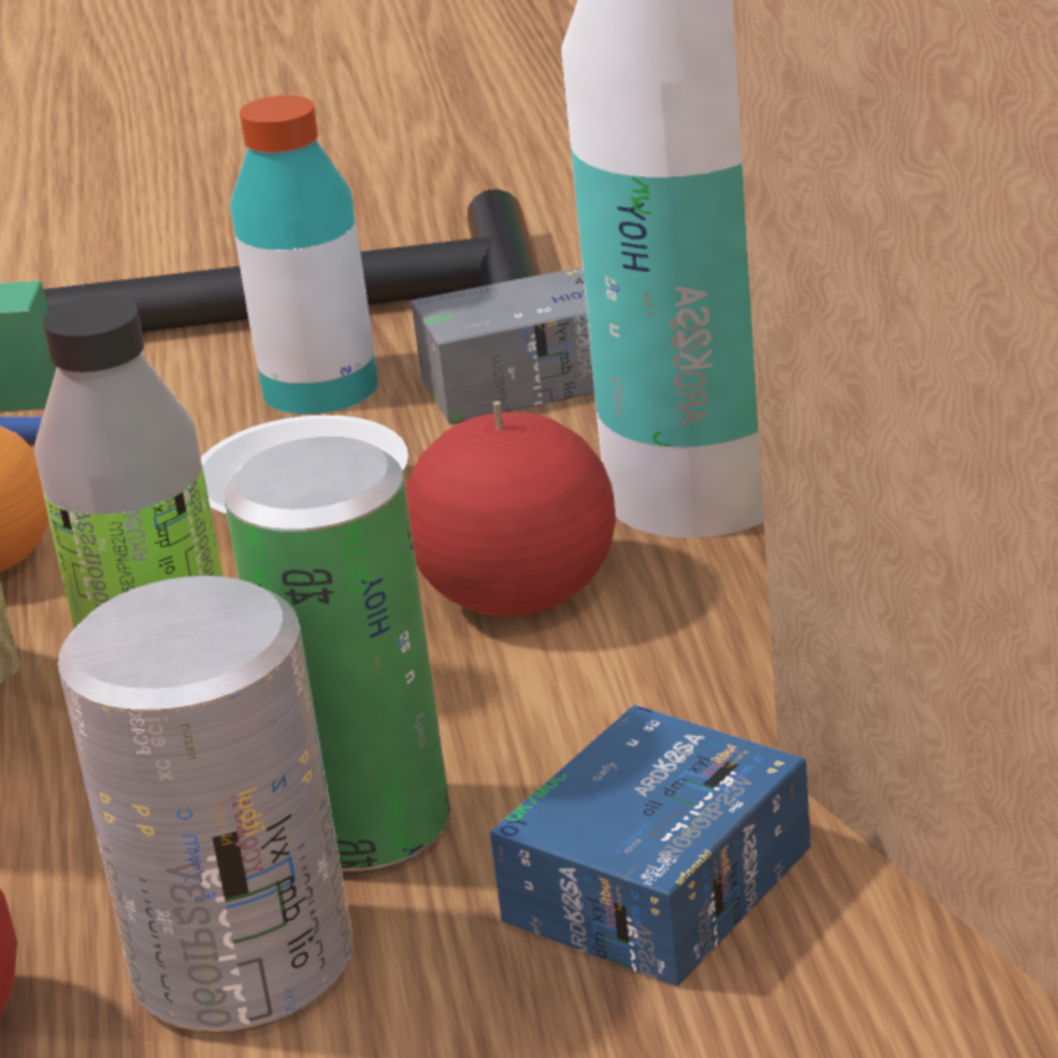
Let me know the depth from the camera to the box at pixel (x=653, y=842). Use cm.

77.3 cm

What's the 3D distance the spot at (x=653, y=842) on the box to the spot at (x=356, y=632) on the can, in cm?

10.9 cm

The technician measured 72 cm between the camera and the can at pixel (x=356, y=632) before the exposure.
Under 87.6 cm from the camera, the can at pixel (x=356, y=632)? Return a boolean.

True

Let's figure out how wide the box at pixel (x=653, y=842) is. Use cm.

7.4 cm

